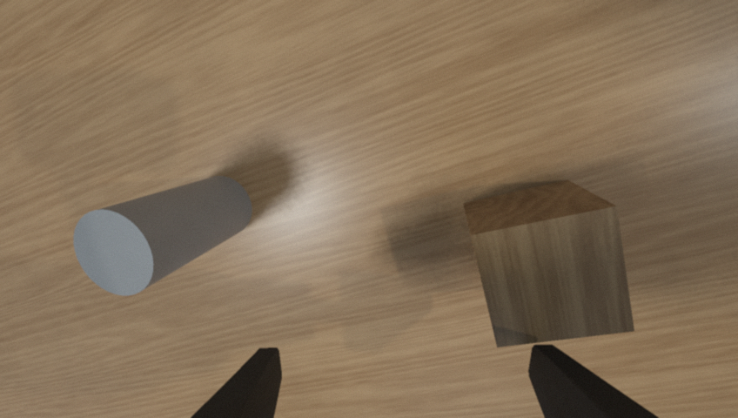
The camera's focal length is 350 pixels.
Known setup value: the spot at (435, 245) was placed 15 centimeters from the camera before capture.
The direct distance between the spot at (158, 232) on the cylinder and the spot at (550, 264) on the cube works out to 12 centimeters.
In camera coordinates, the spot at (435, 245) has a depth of 15 centimeters.
